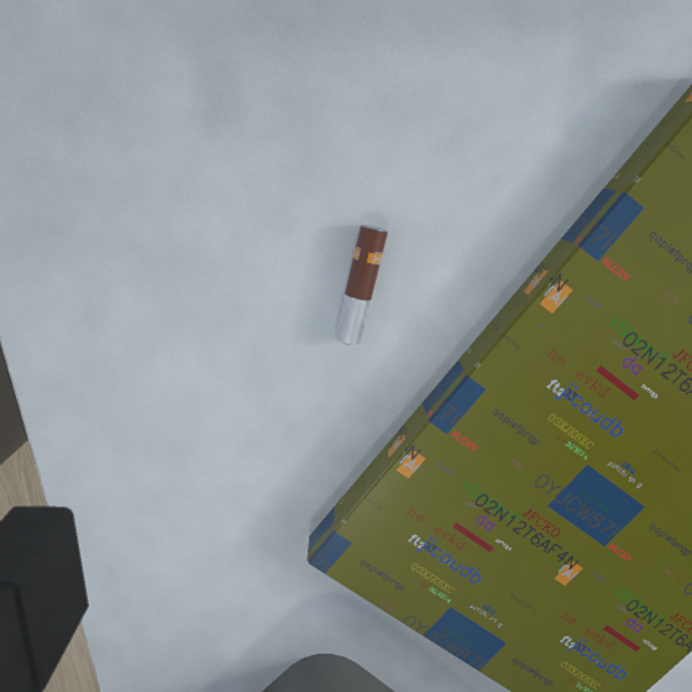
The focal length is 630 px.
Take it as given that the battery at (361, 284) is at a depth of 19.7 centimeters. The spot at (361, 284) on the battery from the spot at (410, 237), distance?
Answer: approximately 2.3 centimeters
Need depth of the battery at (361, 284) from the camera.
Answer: 19.7 centimeters
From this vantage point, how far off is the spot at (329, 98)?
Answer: approximately 18.9 centimeters
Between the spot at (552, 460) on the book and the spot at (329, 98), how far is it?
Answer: approximately 13.6 centimeters
